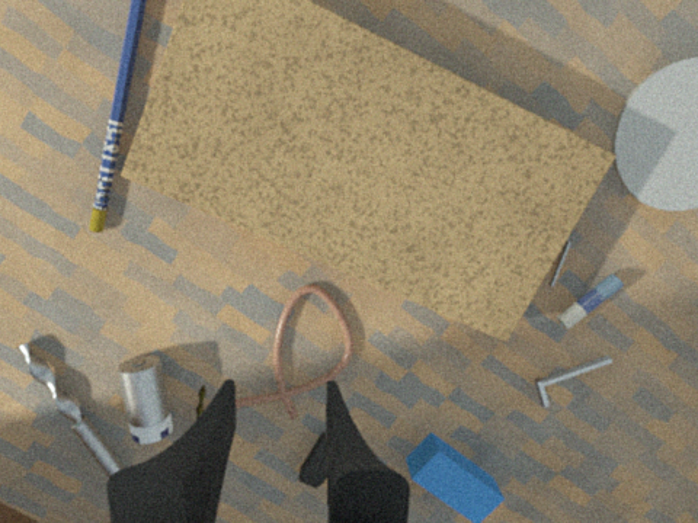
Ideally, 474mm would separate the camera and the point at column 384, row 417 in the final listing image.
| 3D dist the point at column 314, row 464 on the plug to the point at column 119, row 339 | 155mm |
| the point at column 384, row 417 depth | 363mm |
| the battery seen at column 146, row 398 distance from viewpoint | 317mm |
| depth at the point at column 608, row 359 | 360mm |
